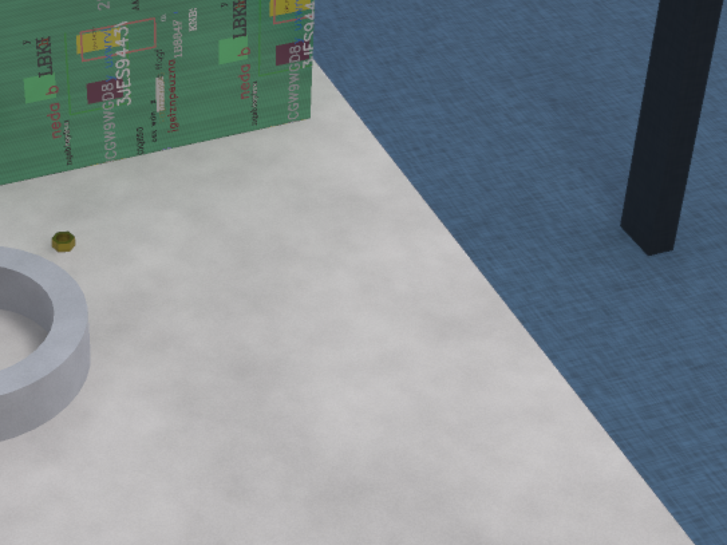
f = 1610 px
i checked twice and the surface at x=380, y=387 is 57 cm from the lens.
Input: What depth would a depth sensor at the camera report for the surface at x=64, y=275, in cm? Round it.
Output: 58 cm
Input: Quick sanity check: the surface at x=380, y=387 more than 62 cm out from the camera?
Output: No
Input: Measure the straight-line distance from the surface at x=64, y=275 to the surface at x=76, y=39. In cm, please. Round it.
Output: 11 cm
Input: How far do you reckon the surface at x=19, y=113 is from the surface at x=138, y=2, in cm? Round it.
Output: 7 cm
